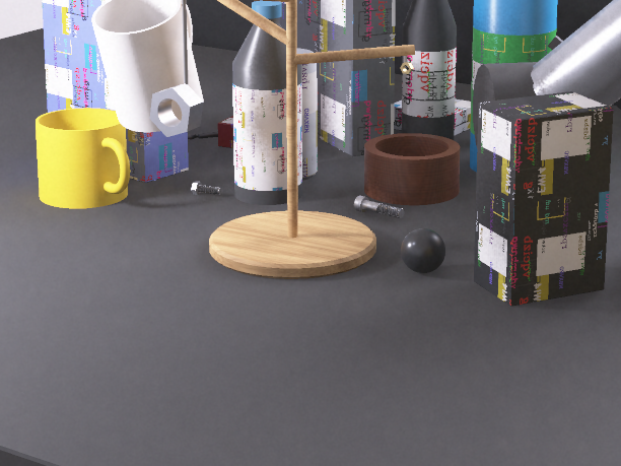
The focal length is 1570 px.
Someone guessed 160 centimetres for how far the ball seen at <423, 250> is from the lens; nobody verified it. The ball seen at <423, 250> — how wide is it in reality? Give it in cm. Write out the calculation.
Depth ≈ 138.1 cm
Edges: (401, 250), (444, 250)
Size in the image = 444 − 401 = 43 px
True size = depth × size in the image / focal length = 138.1 × 43 / 1570 = 3.8 cm
